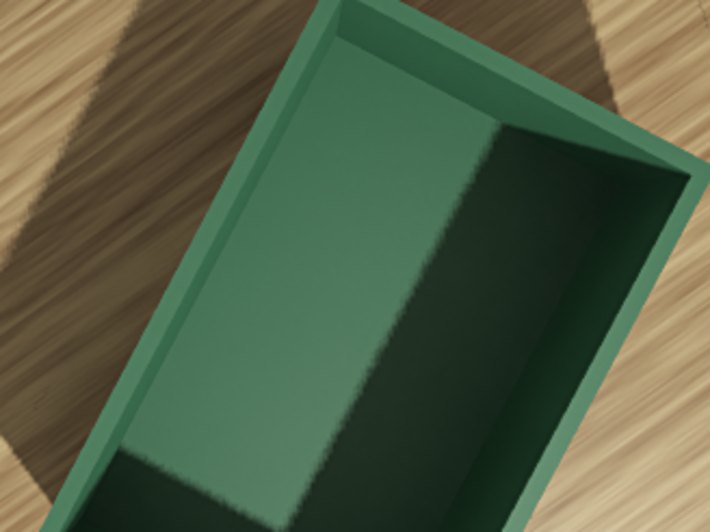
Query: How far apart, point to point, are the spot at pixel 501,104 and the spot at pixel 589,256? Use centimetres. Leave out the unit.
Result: 4.8
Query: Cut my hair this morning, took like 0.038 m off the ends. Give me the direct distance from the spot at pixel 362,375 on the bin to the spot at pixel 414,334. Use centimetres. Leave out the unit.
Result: 1.8
